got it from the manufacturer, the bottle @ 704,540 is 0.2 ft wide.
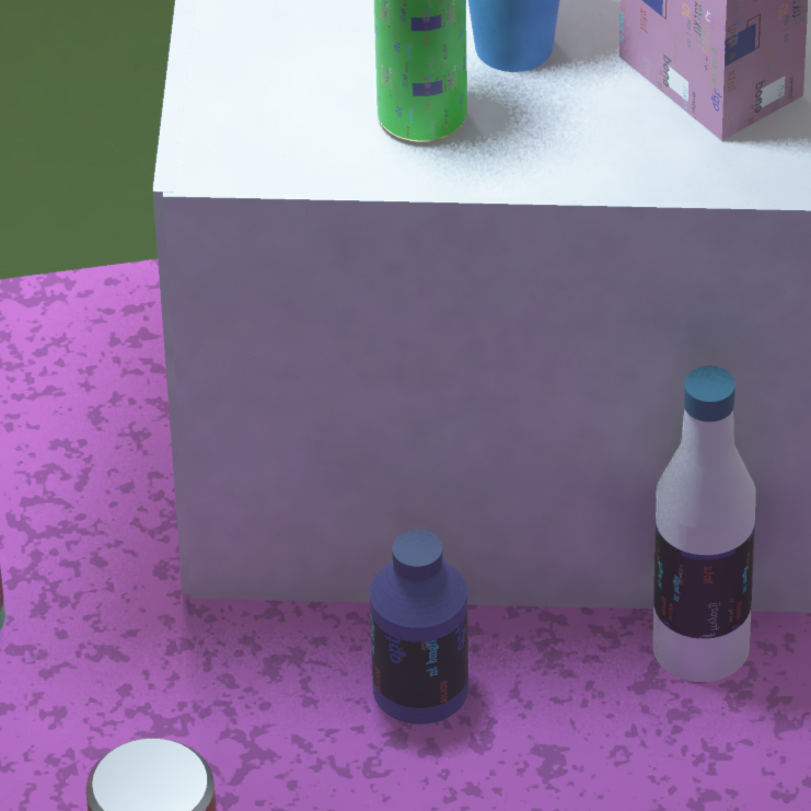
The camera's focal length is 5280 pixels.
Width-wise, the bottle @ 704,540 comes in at 0.2 ft.
